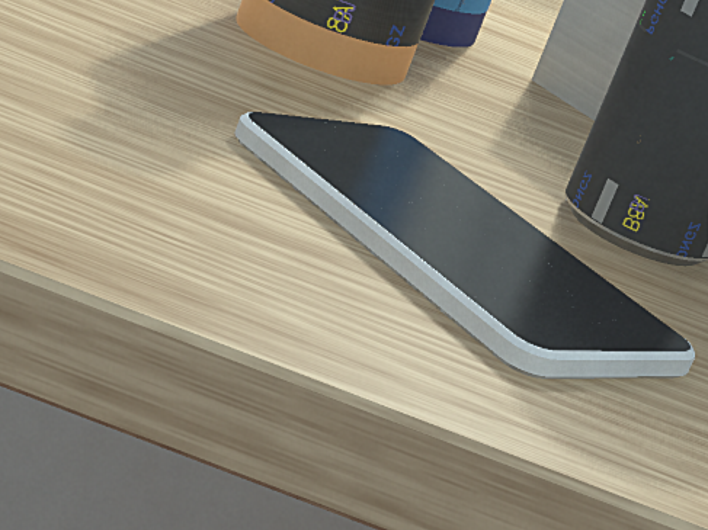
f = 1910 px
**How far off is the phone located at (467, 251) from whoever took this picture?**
Somewhere near 53 centimetres.

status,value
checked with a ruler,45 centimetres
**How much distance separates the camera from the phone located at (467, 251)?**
It's 45 centimetres, as stated.

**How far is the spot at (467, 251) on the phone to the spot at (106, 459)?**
82 centimetres

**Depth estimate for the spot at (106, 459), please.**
124 centimetres.

